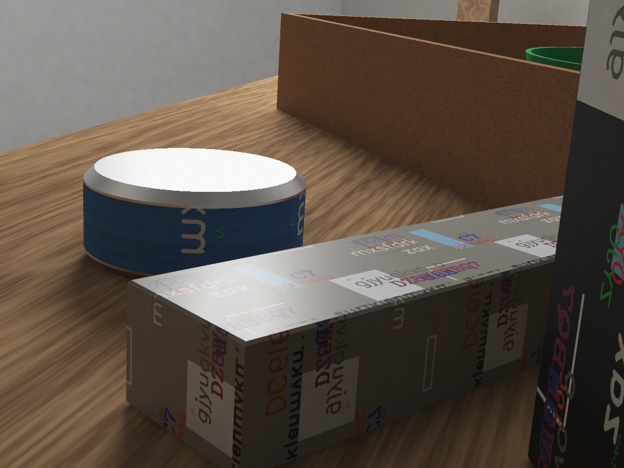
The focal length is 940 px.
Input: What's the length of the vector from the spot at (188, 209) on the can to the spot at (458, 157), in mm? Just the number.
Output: 217
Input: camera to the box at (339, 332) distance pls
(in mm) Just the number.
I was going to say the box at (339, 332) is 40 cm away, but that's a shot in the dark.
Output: 222
